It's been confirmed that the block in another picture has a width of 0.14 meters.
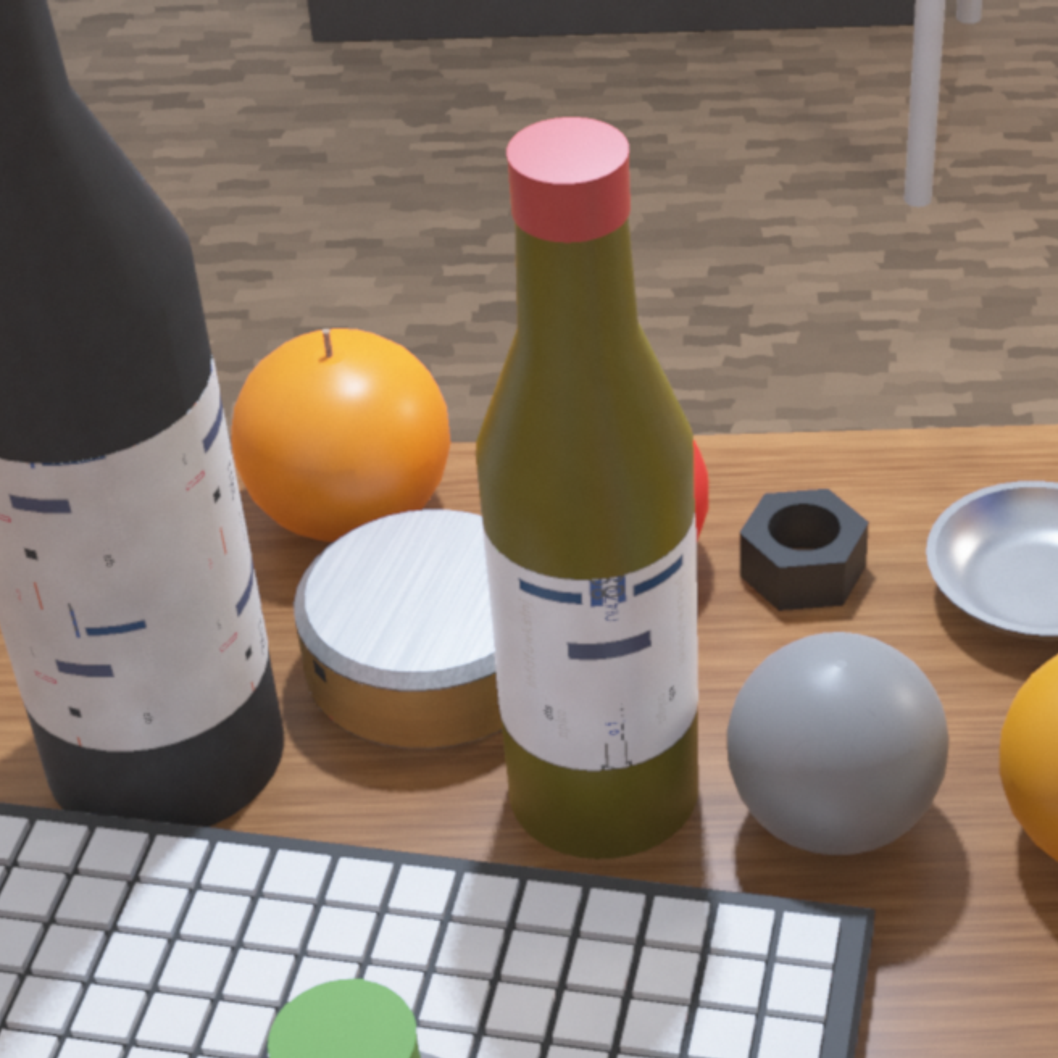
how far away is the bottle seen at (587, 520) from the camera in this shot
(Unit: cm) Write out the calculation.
Actual size ≈ 5.8 cm
Opposite edges: (479, 493), (693, 484)
Size in pixels = √((693 - 479)² + (493 - 484)²) = 214 px
Focal length ≈ 2330 px
Depth = focal length · actual size / size in pixels = 2330 · 5.8 / 214 = 63.1 cm
